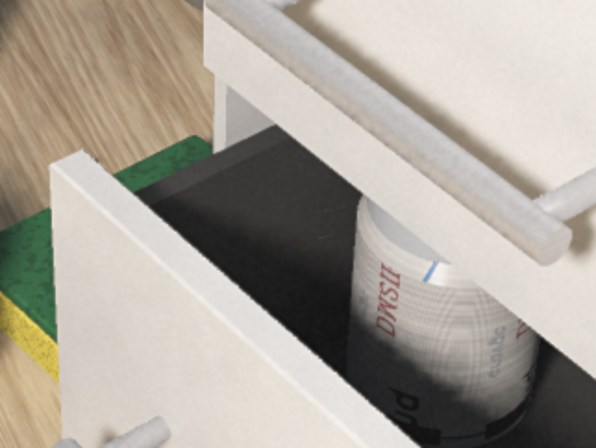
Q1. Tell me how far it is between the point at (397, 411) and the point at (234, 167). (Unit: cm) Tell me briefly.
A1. It's about 10.4 cm.

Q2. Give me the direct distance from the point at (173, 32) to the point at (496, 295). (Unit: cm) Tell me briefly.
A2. Roughly 36.6 cm in a straight line.

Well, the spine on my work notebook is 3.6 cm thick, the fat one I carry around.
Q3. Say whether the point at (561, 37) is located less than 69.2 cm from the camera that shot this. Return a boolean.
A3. true

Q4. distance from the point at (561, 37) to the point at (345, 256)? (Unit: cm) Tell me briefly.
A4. I get 23.9 cm.

